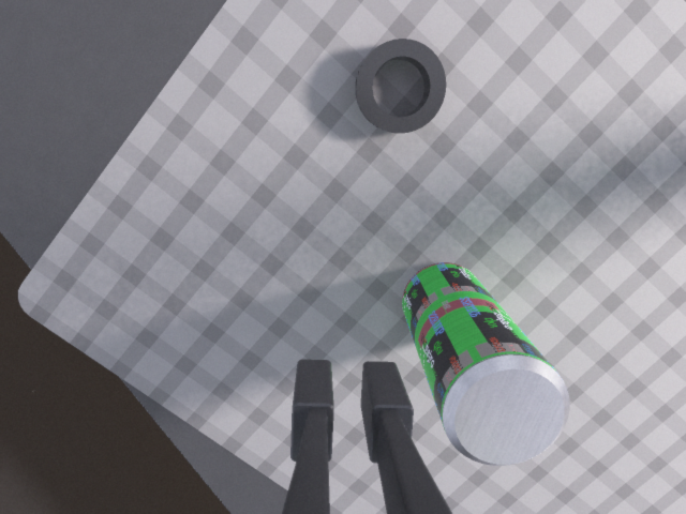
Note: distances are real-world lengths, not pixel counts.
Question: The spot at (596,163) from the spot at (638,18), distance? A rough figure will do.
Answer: Straight-line distance, the spot at (596,163) to the spot at (638,18): 8 centimetres.

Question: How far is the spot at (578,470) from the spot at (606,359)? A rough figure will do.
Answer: Going straight from the spot at (578,470) to the spot at (606,359) covers 9 centimetres.

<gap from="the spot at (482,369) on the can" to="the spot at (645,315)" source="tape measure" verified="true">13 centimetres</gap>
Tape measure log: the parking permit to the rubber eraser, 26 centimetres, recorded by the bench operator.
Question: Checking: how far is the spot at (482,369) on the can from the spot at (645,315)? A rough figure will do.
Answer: Measured in 3D, the distance from the spot at (482,369) on the can to the spot at (645,315) is 13 centimetres.

